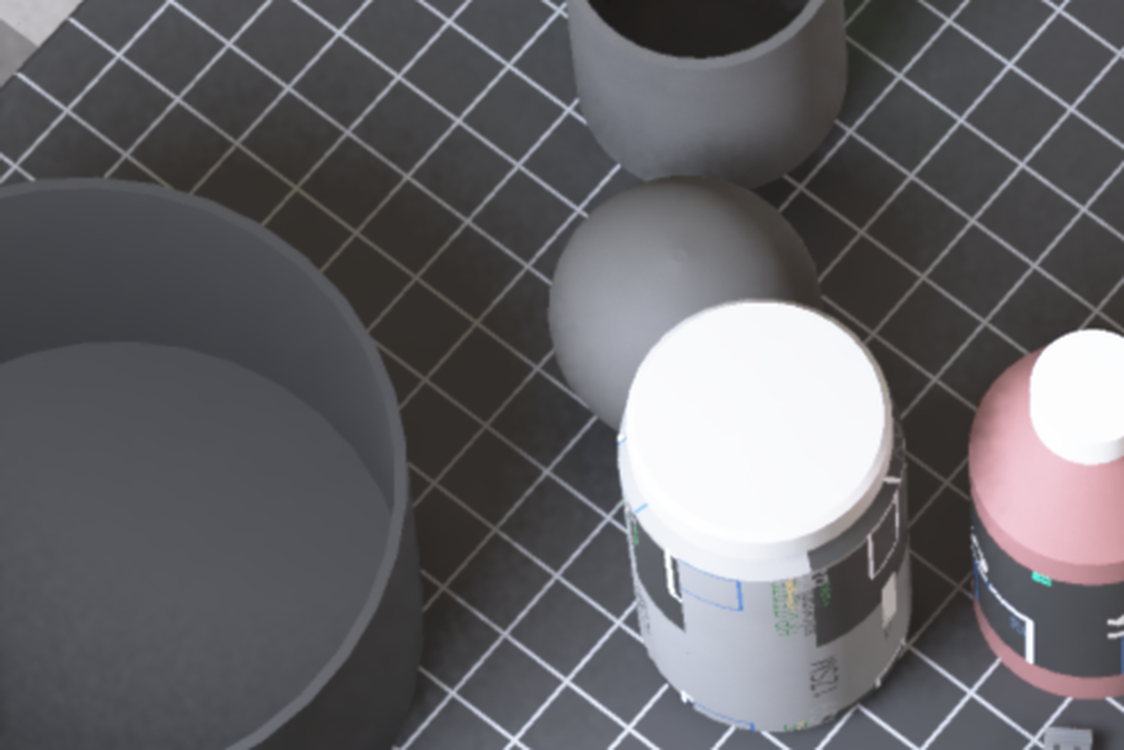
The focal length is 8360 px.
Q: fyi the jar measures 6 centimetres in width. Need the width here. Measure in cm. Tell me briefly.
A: Using the given value, 6 centimetres.
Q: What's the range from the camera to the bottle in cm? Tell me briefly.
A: 179 centimetres.
